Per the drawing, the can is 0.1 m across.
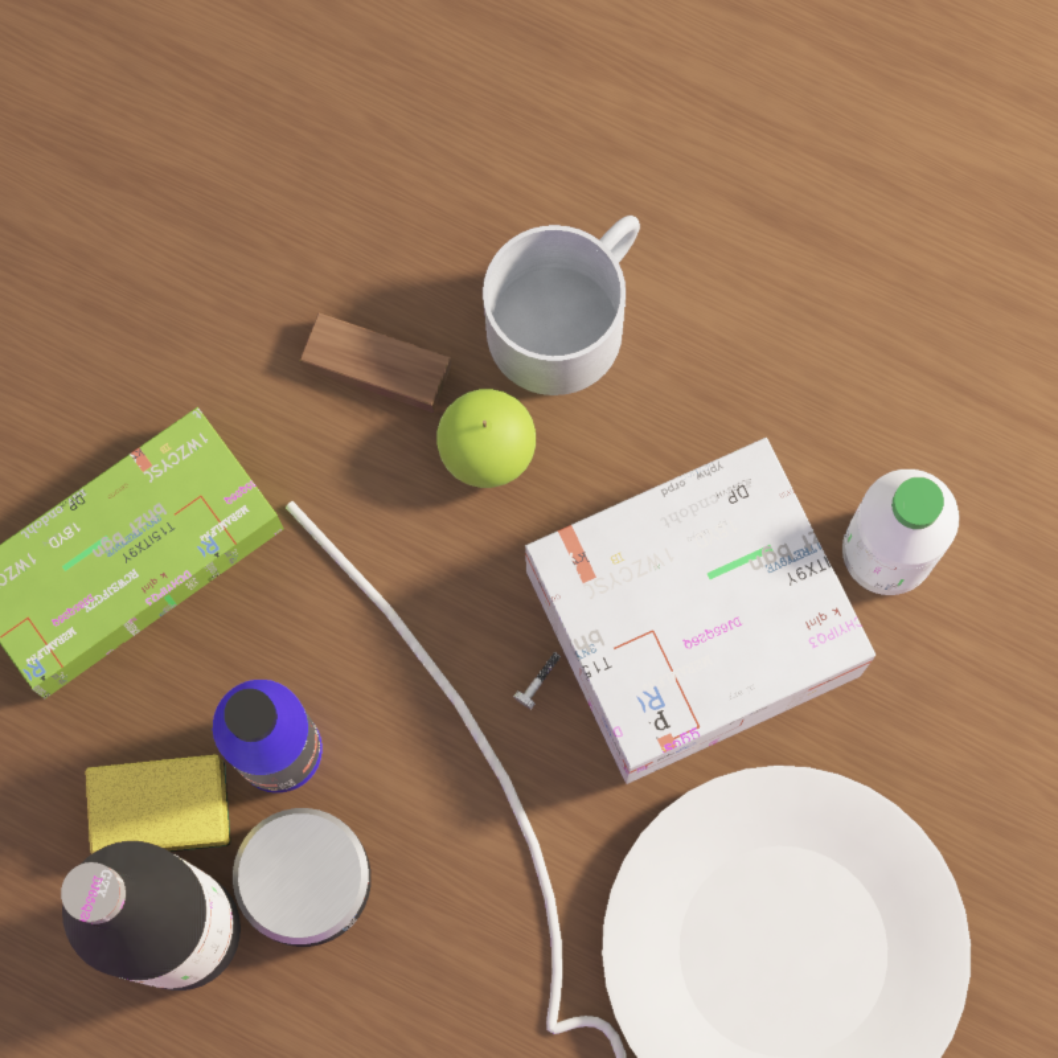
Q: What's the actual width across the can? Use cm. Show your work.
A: Actual size = 10.0 cm (from the question)
Answer: 10.0 cm
